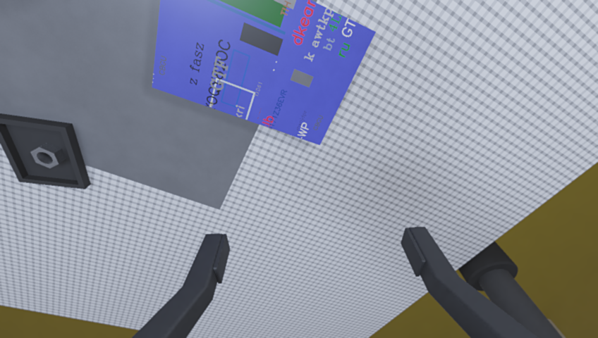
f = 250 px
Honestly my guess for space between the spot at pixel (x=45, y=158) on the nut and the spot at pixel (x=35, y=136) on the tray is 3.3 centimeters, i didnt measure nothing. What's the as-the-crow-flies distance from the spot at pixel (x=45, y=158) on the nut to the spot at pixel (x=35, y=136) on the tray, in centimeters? 2.8 centimeters
